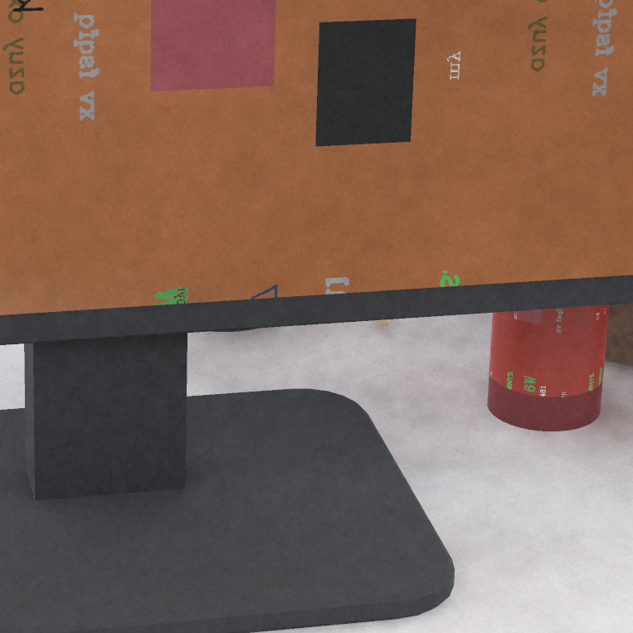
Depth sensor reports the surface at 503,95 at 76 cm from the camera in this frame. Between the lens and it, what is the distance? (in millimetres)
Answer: 760 mm
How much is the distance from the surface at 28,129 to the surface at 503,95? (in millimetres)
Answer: ~137 mm
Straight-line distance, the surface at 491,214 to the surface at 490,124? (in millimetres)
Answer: ~28 mm
